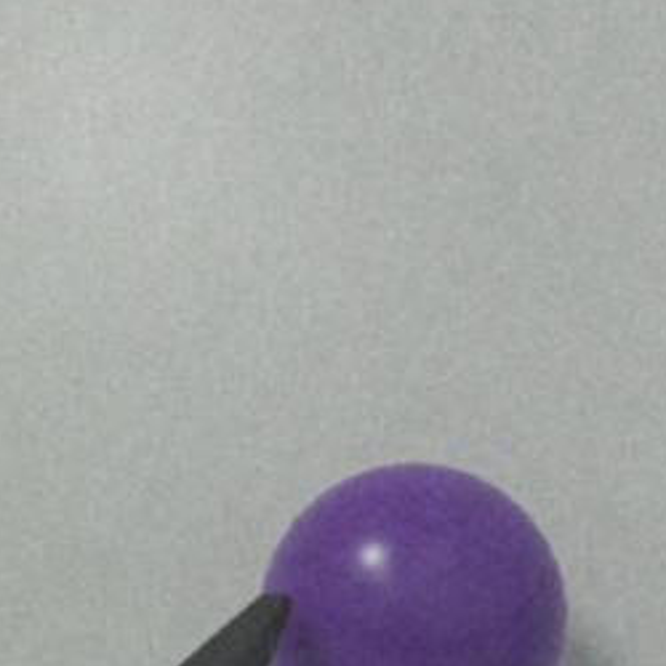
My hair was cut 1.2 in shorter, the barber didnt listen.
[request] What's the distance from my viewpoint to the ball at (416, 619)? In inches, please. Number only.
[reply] 4.9
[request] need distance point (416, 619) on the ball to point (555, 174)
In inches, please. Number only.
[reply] 6
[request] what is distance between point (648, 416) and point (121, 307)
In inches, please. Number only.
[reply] 6.1
